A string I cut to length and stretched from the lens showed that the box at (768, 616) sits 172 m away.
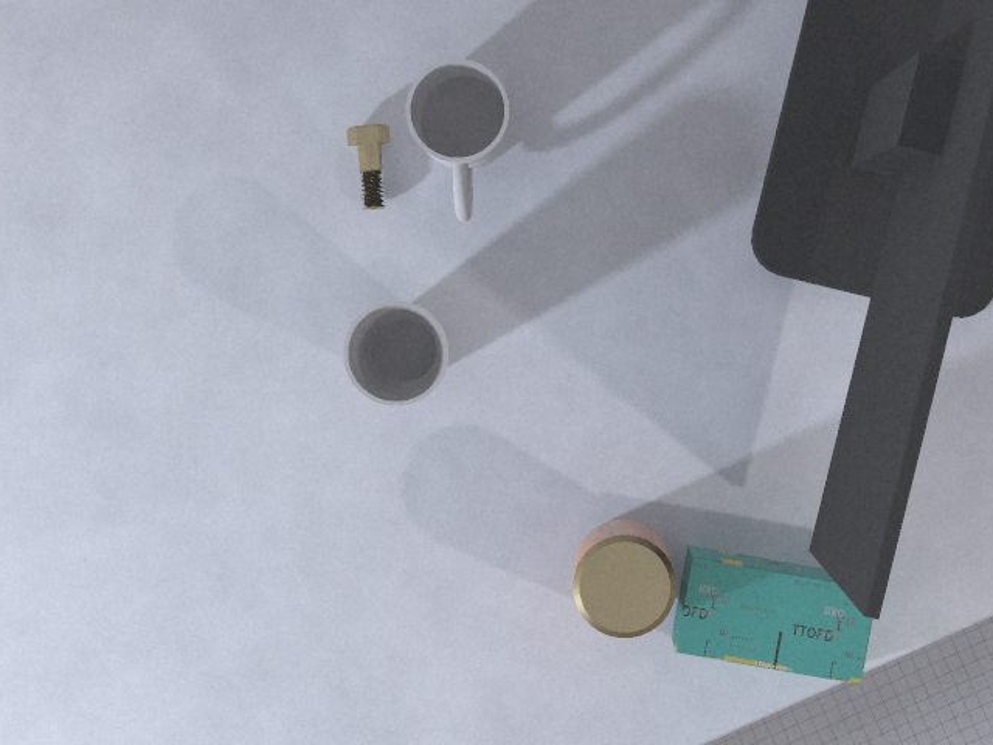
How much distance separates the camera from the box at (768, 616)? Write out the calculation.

172 m can't be right, so I'll go by the picture.
Physical size ≈ 12.7 cm
Edge pixels: (678, 598), (869, 631)
Apparent size = √((869 - 678)² + (631 - 598)²) = 194 px
Focal length ≈ 2650 px
Depth = focal length × physical size / apparent size = 2650 × 12.7 / 194 = 173.5 cm
